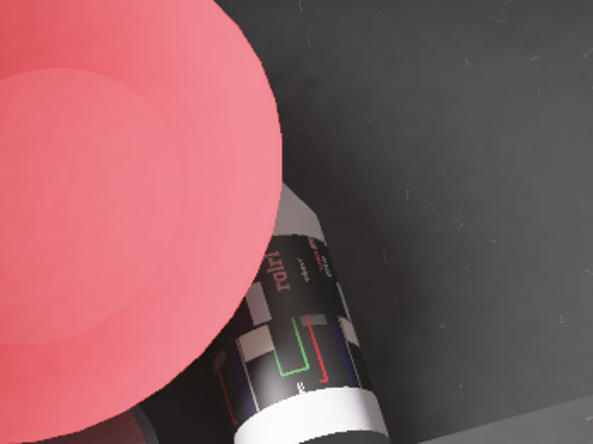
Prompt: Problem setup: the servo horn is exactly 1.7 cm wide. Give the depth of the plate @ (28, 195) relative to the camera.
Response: The camera is separated from the plate @ (28, 195) by 77.8 cm.

